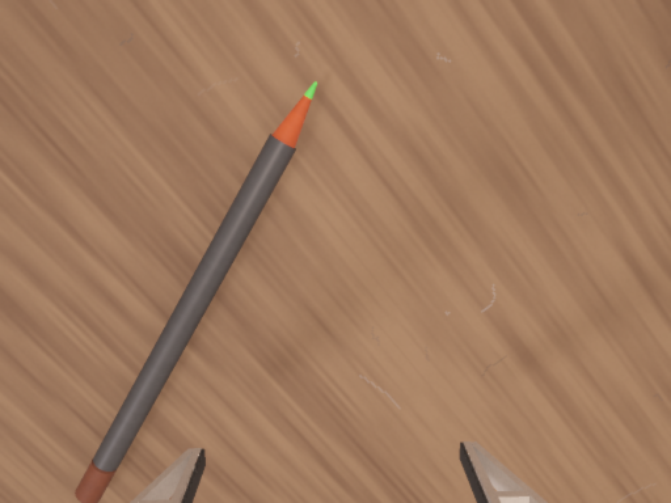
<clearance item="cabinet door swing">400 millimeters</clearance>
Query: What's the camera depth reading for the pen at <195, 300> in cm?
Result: It's about 14.8 centimetres away.
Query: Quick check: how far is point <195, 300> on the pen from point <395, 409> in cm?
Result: About 6.9 centimetres apart.
